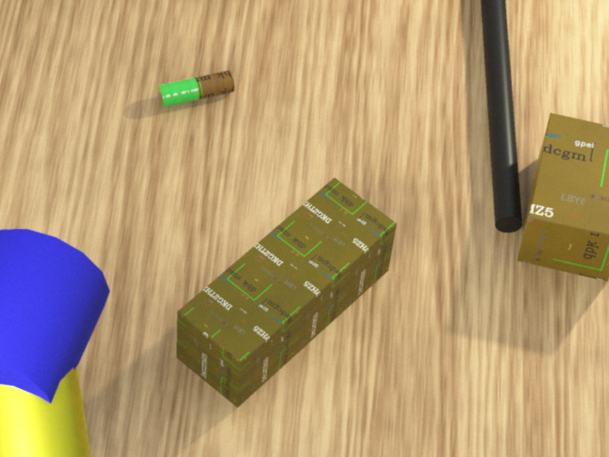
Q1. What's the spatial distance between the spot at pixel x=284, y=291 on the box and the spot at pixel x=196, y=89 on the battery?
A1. 0.28 metres

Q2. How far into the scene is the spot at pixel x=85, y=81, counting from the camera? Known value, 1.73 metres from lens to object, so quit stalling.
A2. 1.73 metres

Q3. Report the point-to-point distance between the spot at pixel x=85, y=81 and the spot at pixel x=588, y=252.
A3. 0.5 metres

